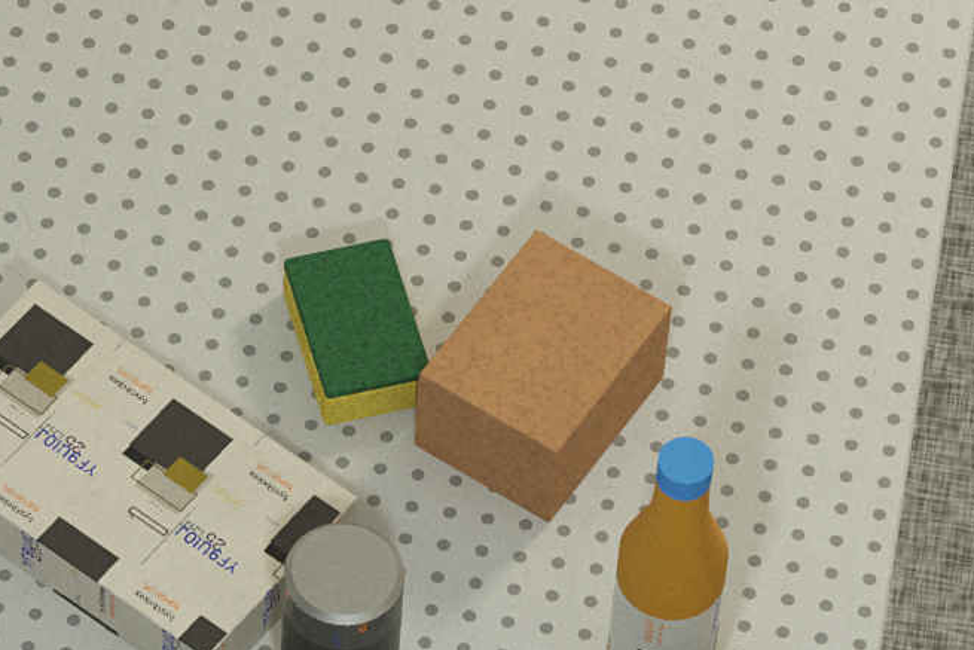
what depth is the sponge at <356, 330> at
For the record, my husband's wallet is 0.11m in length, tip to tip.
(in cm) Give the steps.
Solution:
Real size ≈ 10.2 cm
Edges: (331, 250), (382, 412)
Size in the image = √((382 - 331)² + (412 - 250)²) = 170 px
Focal length ≈ 6820 px
Distance from the camera = focal length · real size / size in the image = 6820 · 10.2 / 170 = 409.2 cm
